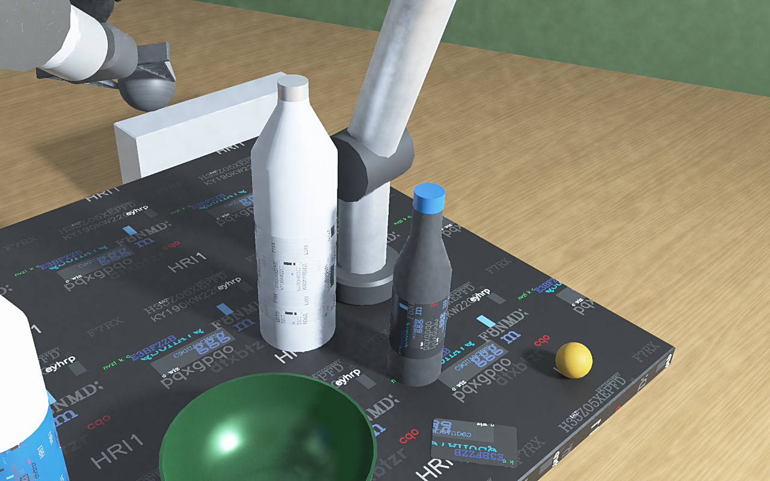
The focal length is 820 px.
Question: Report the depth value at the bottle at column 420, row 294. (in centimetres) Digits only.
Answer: 82.7

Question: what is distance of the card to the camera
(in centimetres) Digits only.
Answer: 83.6

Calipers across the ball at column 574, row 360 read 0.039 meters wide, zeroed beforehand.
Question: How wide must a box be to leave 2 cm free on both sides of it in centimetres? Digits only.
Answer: 7.9

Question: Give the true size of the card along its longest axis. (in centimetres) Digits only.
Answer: 8.6

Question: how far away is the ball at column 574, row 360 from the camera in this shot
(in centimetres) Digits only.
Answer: 89.9

